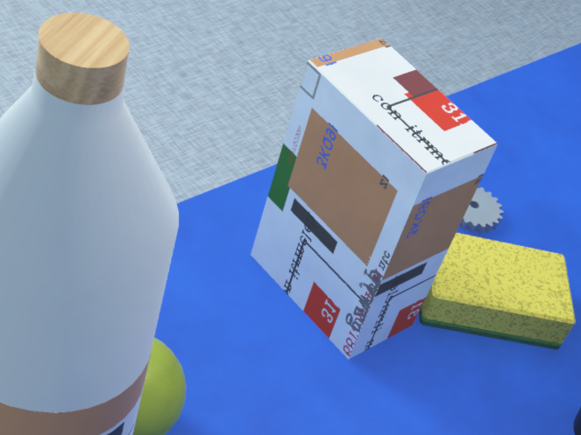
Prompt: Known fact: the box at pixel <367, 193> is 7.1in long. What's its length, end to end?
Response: 7.1in

